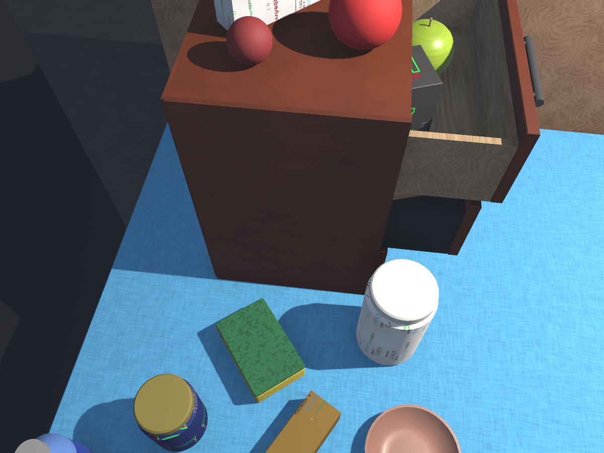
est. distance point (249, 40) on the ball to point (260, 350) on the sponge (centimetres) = 38.3
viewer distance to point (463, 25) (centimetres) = 69.3
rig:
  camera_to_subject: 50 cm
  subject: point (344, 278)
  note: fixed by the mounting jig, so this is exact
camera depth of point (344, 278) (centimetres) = 50
